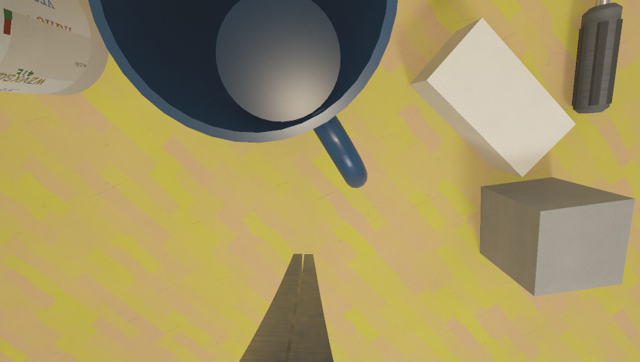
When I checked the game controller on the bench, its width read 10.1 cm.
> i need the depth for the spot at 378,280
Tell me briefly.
Approximately 22 cm.
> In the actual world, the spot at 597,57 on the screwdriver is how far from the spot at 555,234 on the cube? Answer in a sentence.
That's roughly 11.2 cm.
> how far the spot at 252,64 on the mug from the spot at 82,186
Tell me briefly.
About 14.1 cm apart.
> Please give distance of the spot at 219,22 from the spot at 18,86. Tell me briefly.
Roughly 10.3 cm.
